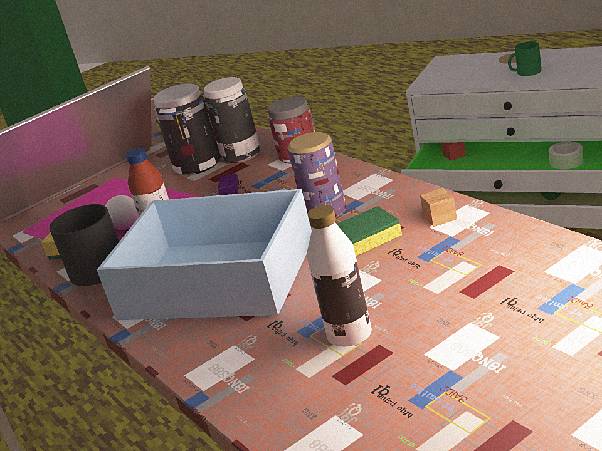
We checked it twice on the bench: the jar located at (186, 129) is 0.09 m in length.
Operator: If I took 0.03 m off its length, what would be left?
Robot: Going by the figure you gave, it's 0.06 m.
